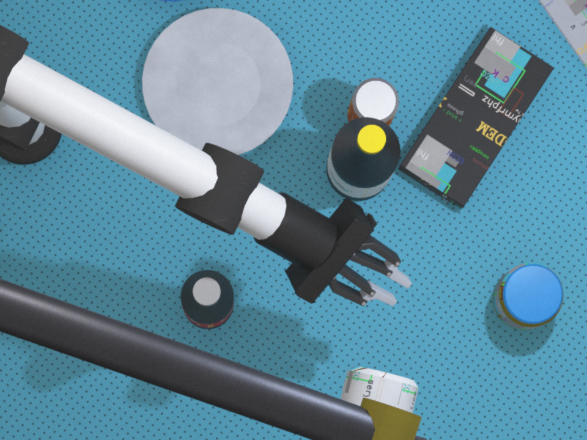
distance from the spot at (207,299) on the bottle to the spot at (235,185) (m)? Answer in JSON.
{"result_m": 0.19}

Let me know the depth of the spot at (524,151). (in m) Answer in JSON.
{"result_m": 3.24}

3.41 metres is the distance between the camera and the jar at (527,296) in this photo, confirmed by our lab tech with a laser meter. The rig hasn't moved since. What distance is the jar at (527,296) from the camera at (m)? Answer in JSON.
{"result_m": 3.41}

